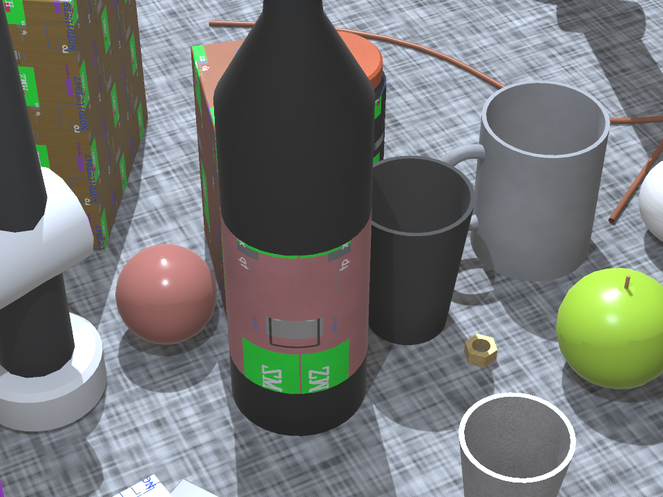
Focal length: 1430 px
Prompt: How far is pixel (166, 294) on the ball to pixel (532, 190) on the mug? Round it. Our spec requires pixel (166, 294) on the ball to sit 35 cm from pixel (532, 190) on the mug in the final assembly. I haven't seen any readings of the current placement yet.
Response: 25 cm.

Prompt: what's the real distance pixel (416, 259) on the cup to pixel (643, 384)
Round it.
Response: 17 cm.

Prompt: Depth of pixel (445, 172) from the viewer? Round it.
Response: 93 cm.

